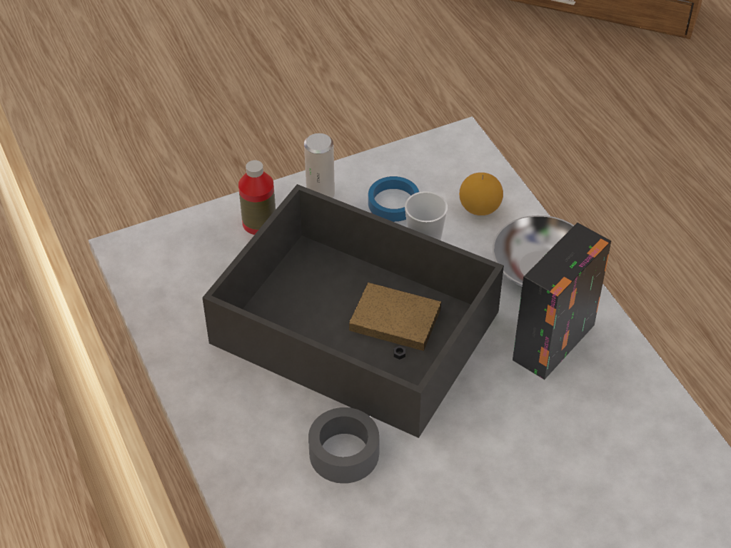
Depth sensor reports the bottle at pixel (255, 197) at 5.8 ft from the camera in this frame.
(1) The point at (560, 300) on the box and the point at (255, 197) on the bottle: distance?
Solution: about 1.5 ft
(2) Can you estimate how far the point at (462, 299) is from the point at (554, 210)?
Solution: about 3.2 ft
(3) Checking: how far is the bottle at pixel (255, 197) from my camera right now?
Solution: 5.8 ft
